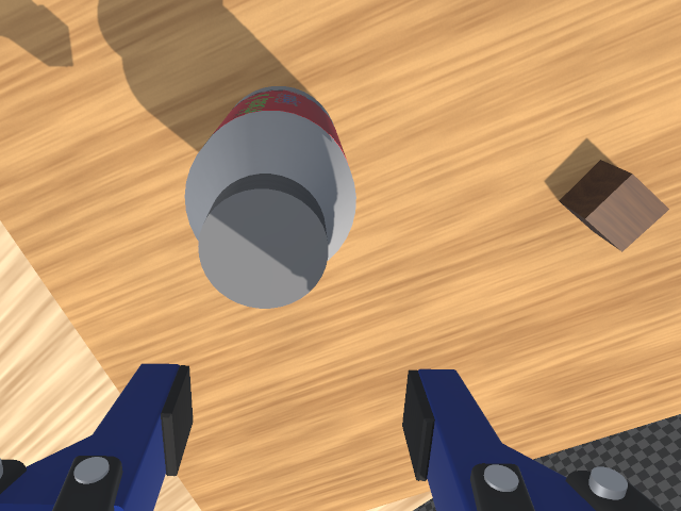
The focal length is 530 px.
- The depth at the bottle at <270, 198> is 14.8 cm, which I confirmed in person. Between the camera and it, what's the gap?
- The answer is 14.8 cm.
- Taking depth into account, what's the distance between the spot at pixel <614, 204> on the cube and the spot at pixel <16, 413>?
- Straight line: 39.8 cm.
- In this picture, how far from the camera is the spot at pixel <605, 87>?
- The depth is 29.2 cm.
